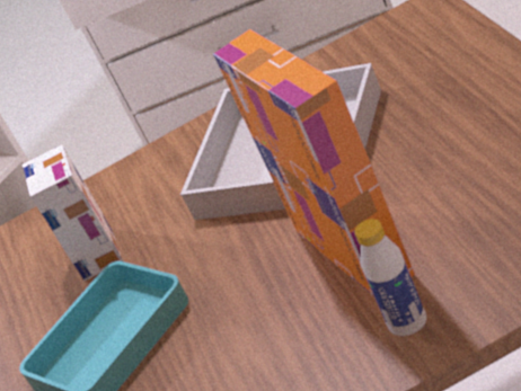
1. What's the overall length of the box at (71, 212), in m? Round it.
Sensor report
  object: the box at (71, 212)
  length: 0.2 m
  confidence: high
0.2 m
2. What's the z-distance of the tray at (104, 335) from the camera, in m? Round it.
approx. 1.8 m
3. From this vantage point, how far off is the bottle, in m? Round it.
approx. 1.5 m
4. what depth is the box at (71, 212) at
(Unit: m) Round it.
approx. 1.8 m
